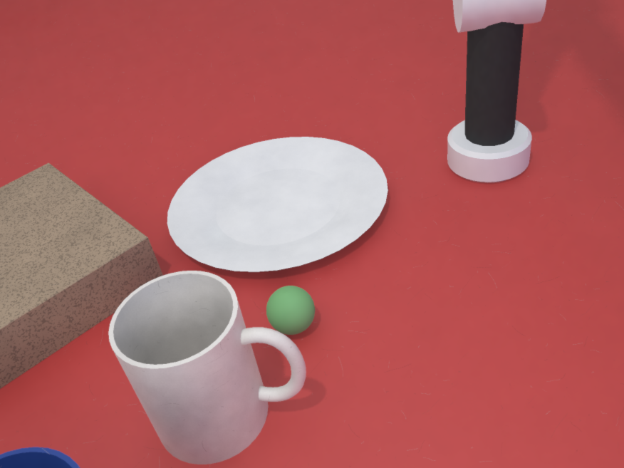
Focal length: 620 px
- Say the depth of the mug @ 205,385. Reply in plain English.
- Roughly 37.6 cm from the viewpoint.
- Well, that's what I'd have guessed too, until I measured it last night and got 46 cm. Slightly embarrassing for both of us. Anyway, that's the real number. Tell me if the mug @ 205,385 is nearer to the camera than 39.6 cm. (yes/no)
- no
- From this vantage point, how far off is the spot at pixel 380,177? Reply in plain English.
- 77.8 cm.
